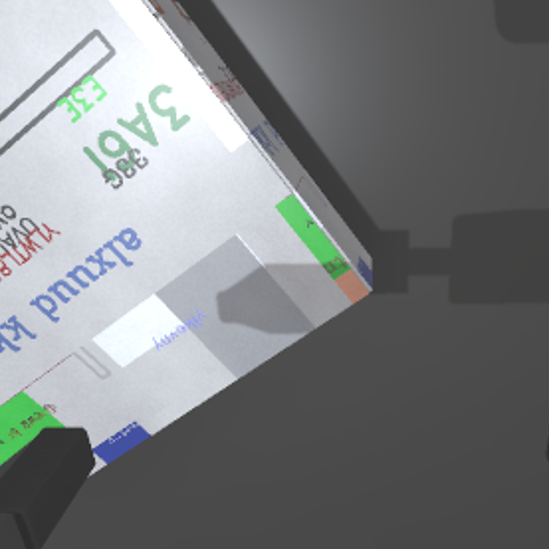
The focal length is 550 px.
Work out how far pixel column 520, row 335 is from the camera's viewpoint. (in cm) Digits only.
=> 18.1
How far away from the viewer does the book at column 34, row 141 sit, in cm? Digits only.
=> 15.3
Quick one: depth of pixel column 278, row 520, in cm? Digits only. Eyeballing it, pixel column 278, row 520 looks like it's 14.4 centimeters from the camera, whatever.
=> 22.8
